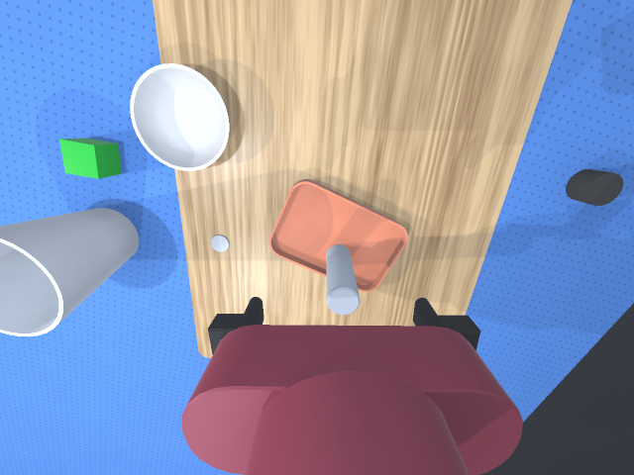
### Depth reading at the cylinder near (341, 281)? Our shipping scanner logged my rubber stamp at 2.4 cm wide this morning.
21.2 cm

